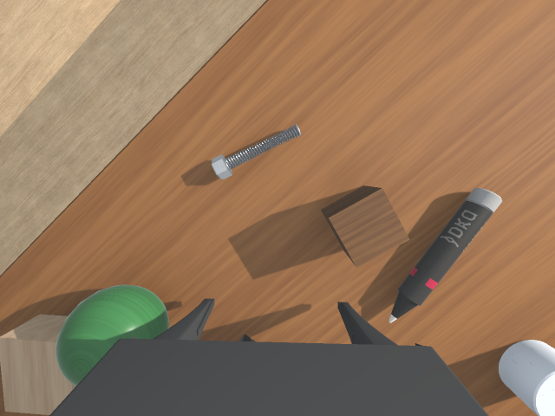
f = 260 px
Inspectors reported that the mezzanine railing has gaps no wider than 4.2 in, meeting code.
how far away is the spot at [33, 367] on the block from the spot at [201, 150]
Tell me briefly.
About 6.8 in.
